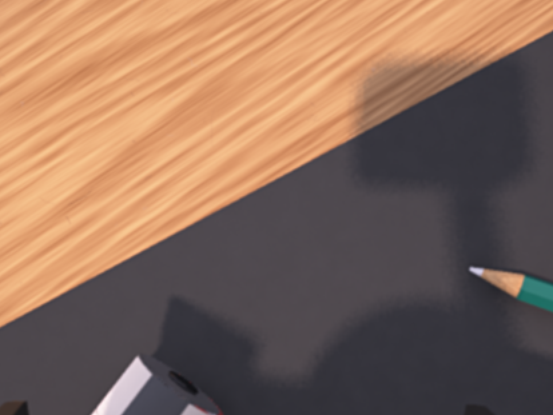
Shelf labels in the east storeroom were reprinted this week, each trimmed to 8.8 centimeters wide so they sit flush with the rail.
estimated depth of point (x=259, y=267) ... 19.3 centimeters
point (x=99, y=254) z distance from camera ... 21.4 centimeters
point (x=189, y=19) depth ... 25.6 centimeters
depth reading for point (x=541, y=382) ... 15.6 centimeters
